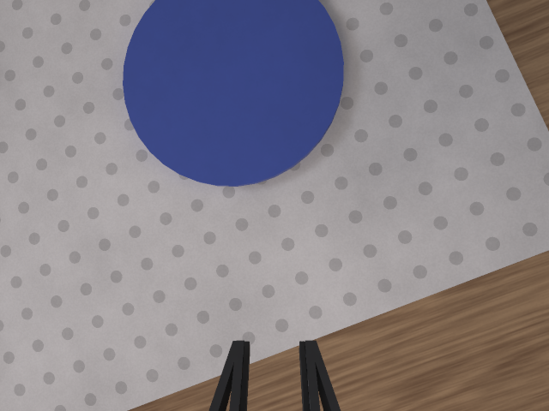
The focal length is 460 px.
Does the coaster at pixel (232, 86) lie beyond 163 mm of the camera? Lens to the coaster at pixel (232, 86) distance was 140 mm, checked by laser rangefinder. Nope.
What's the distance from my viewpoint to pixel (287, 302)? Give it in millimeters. 137 mm.
